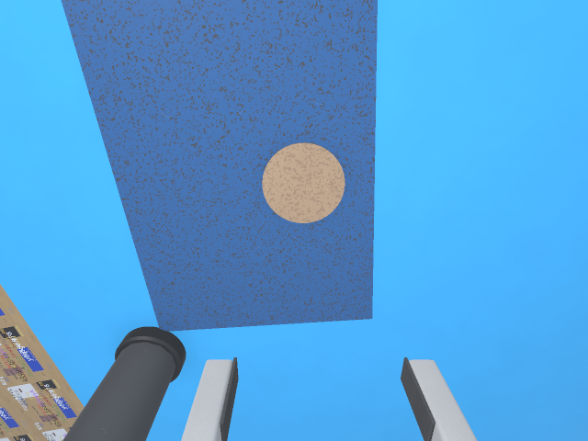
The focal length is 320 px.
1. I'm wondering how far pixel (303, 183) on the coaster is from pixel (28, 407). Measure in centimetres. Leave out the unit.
195.9
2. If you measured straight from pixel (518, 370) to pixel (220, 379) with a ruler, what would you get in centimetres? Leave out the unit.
51.5
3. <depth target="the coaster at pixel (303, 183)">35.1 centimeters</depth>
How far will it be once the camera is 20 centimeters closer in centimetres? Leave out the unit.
15.1
